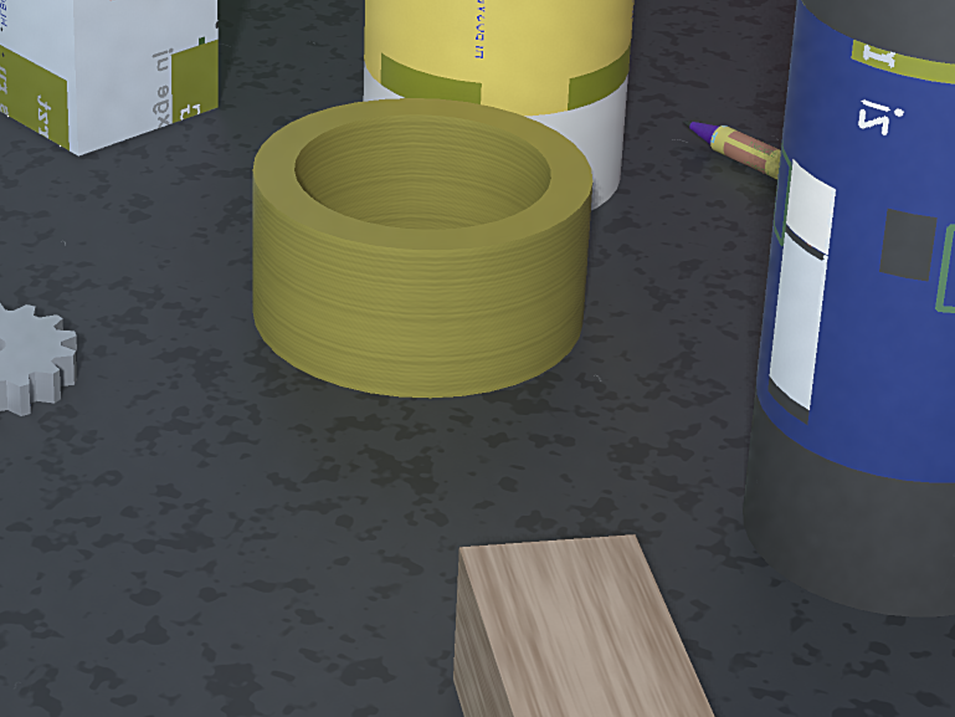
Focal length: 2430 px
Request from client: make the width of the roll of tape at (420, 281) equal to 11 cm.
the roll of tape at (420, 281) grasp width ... 10 cm
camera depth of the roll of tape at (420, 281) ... 68 cm
